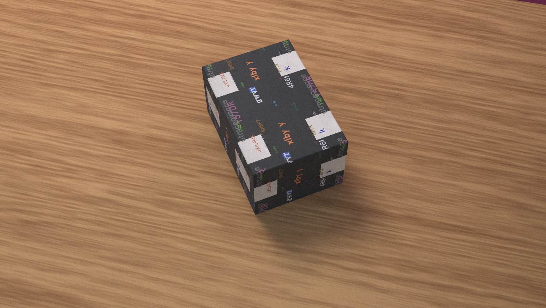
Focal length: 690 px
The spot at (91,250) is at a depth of 55.3 centimeters.
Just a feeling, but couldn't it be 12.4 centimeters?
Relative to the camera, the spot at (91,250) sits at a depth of 55.3 centimeters.
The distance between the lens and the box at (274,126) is 54.3 centimeters.
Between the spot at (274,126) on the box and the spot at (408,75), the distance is 17.5 centimeters.
